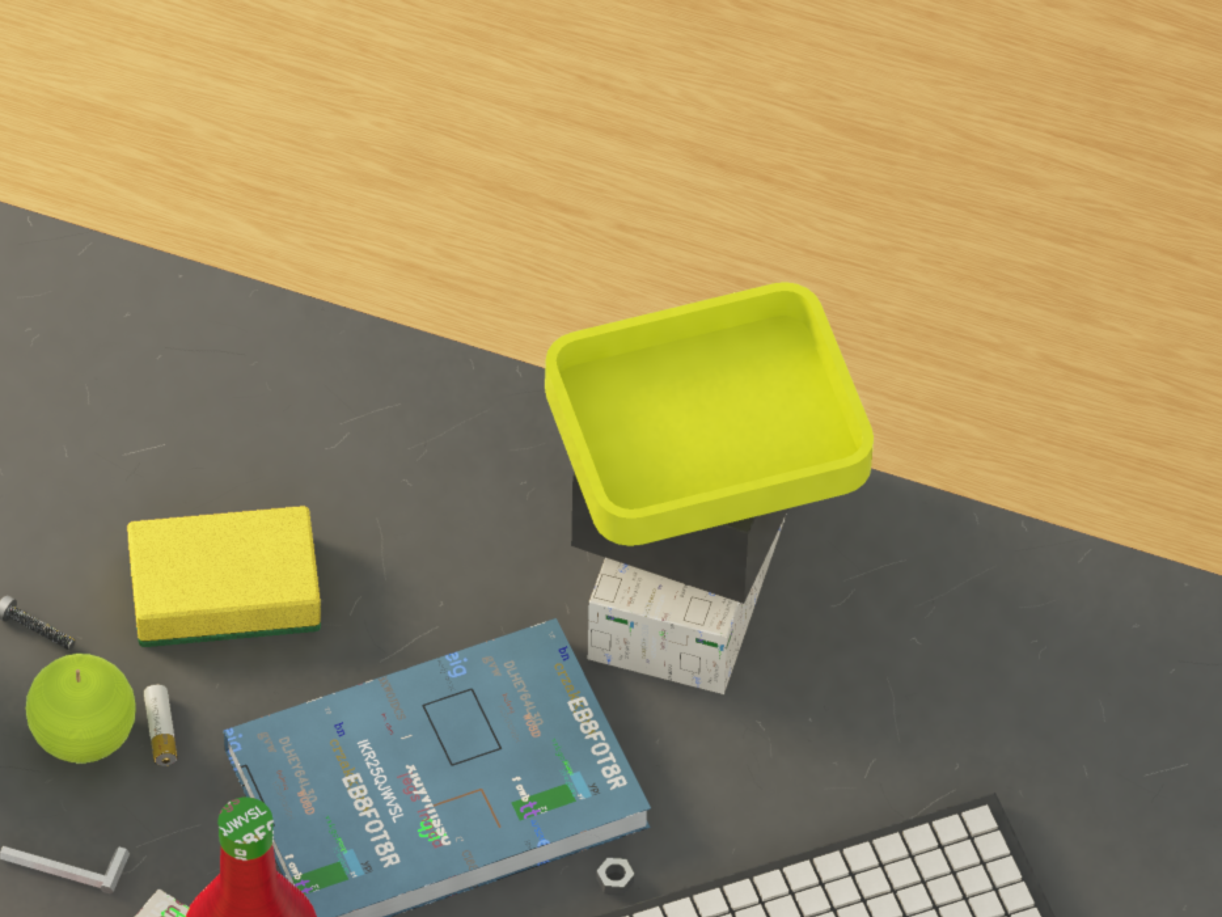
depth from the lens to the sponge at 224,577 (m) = 4.3
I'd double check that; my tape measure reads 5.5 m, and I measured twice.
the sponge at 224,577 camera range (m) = 5.5
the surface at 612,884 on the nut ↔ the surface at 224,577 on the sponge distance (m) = 0.4
